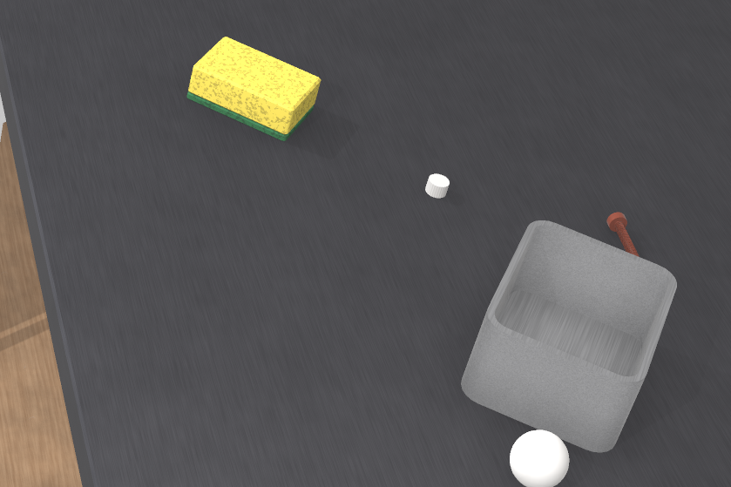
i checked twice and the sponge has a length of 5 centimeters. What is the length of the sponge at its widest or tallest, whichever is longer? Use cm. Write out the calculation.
Actual span ≈ 5.0 cm (your figure)
Answer: 5.0 cm
